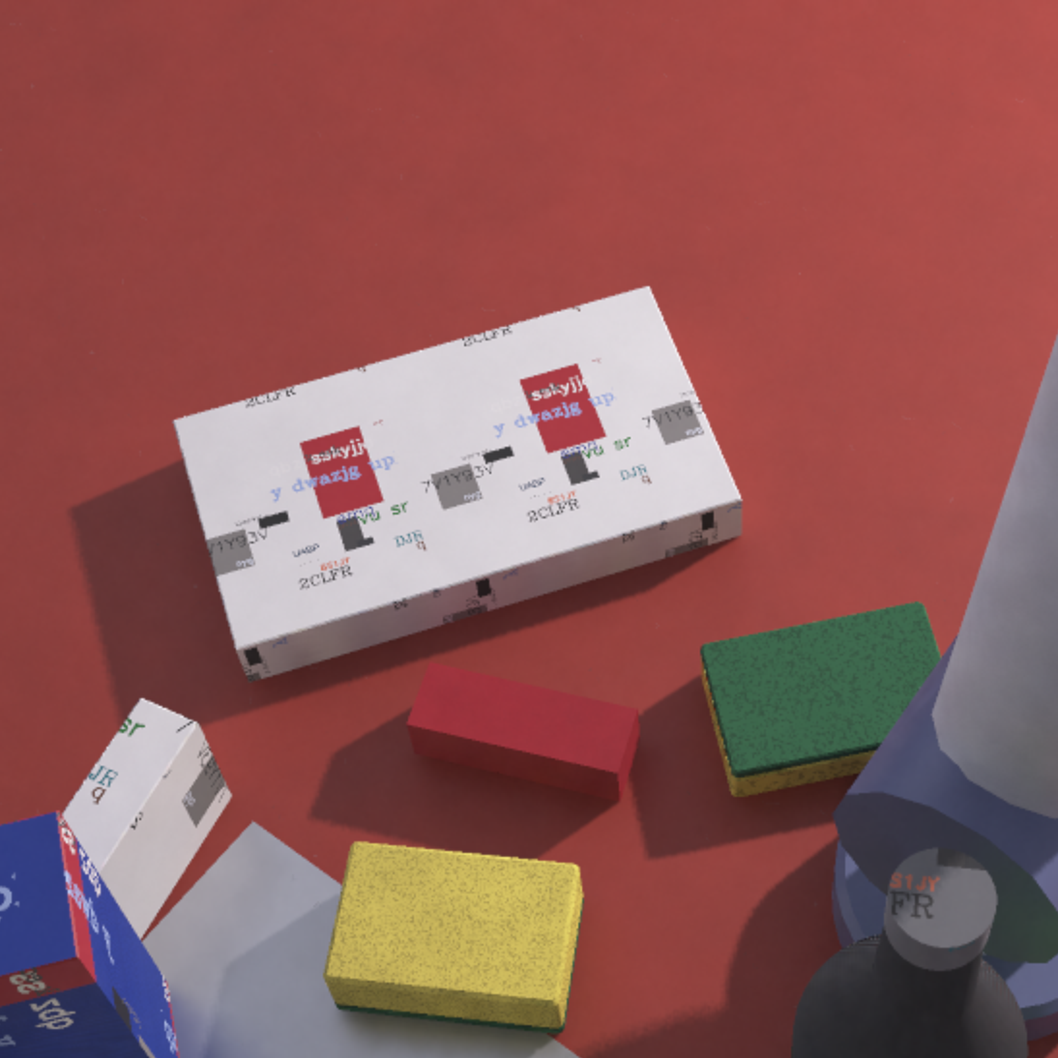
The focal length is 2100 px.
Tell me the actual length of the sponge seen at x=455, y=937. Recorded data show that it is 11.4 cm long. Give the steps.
Actual size = 11.4 cm, as given
Answer: 11.4 cm
